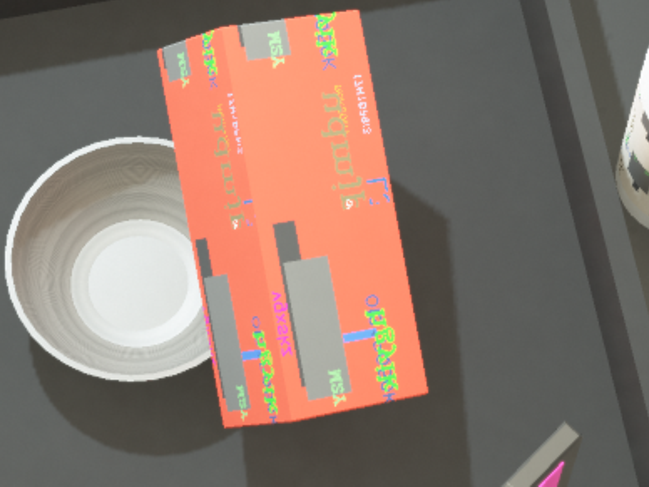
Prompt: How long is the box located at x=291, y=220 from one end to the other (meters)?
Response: My estimate is 0.19 m.

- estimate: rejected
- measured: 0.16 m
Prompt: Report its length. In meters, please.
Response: 0.16 m end to end.

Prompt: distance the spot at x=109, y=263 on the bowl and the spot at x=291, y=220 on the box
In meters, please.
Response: 0.13 m

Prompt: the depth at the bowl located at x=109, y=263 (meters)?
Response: 1.31 m.

